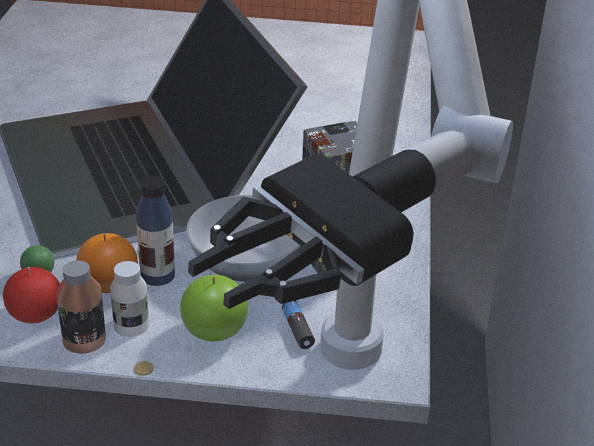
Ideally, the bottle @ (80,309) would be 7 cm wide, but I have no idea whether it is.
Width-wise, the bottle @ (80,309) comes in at 5 cm.
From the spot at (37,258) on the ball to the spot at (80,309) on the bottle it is 16 cm.
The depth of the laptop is 159 cm.
